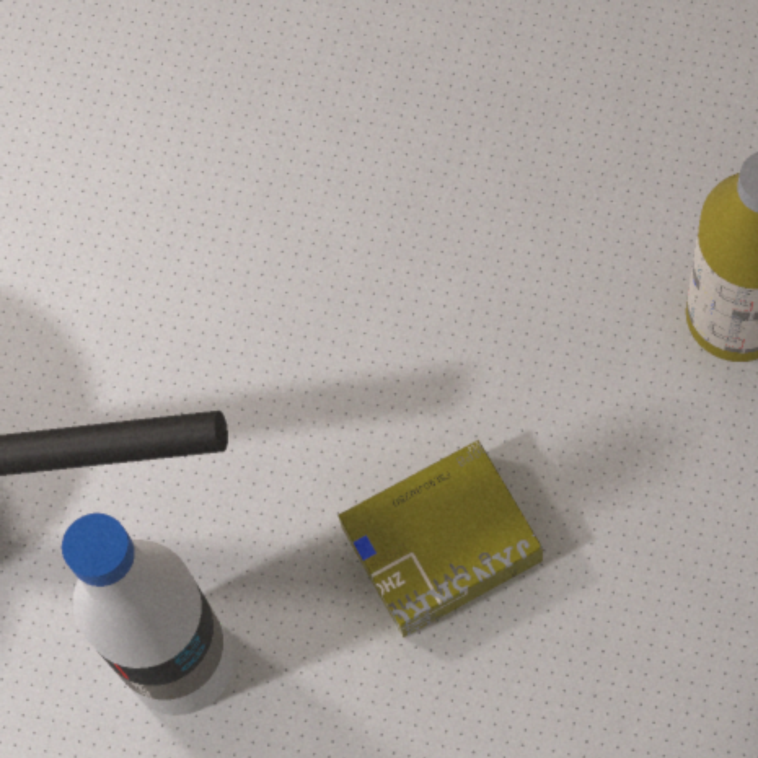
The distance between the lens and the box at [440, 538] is 114 centimetres.
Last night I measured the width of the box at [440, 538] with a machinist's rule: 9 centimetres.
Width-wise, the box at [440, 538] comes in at 9 centimetres.
